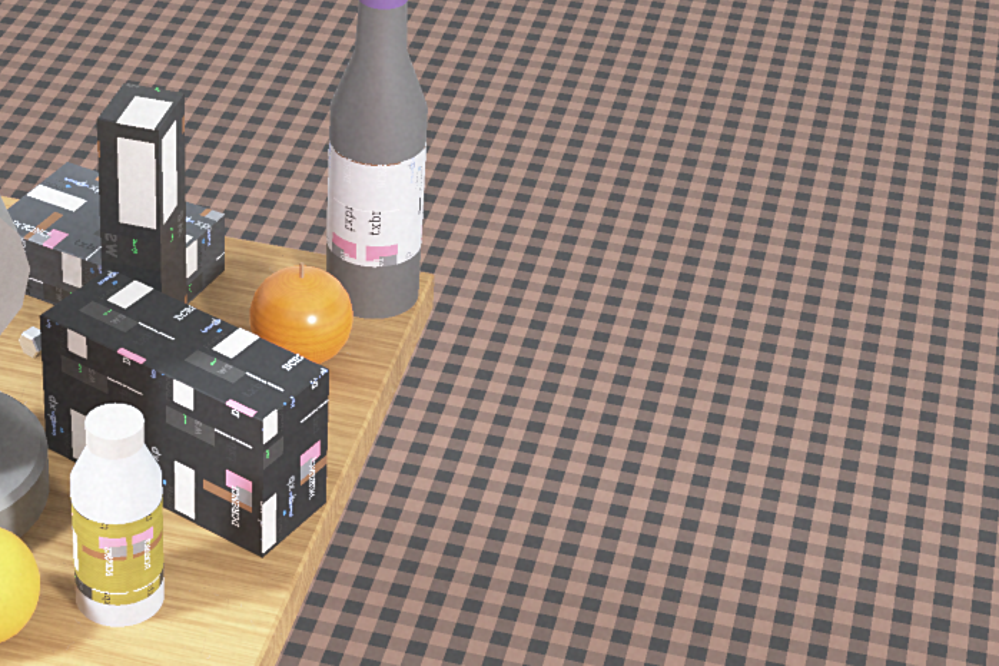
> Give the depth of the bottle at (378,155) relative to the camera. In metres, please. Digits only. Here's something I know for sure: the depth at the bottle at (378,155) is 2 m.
2
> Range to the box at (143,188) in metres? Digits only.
1.89
